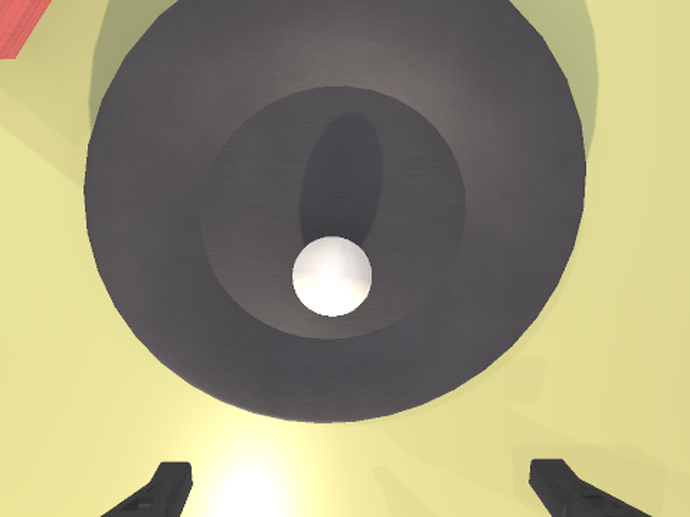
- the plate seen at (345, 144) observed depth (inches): 8.9
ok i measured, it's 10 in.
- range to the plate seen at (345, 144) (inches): 10
